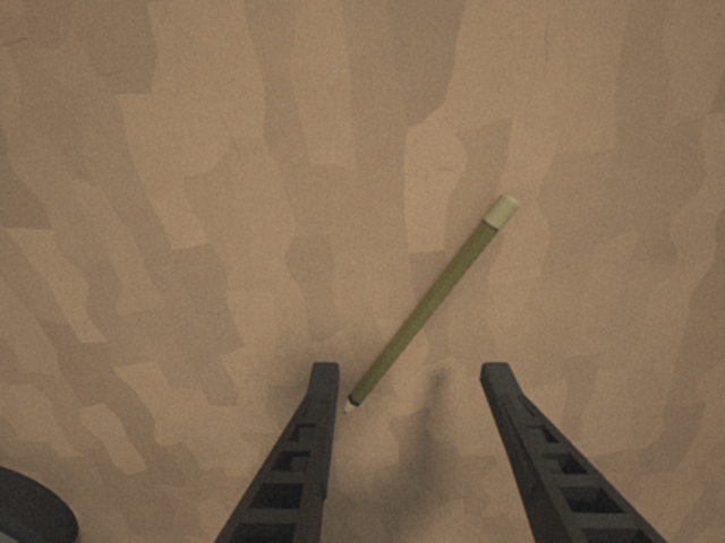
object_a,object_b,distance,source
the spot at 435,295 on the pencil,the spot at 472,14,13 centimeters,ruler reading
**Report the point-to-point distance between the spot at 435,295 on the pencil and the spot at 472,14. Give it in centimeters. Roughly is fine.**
13

